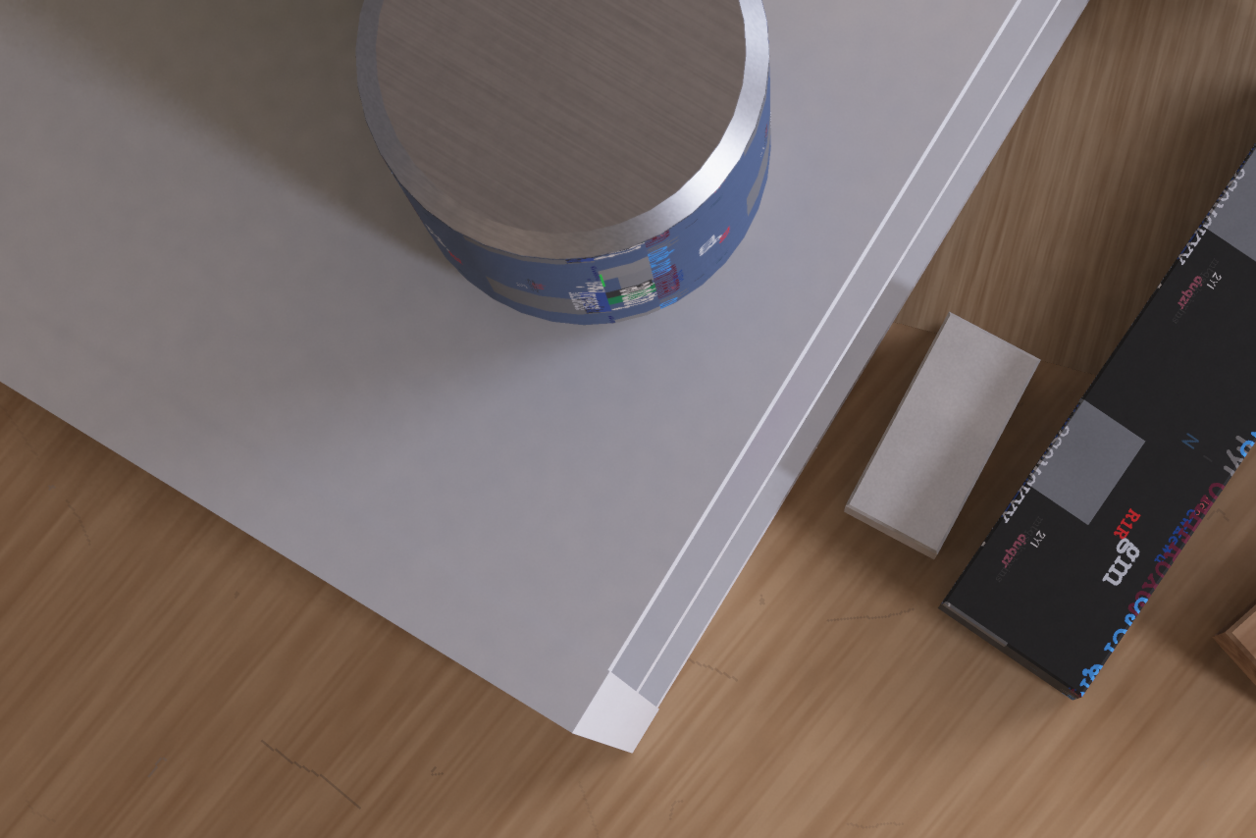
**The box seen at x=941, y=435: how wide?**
around 29 millimeters

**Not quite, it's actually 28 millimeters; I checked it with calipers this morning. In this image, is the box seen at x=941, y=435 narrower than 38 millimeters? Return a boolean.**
true

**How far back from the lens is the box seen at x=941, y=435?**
around 1122 millimeters

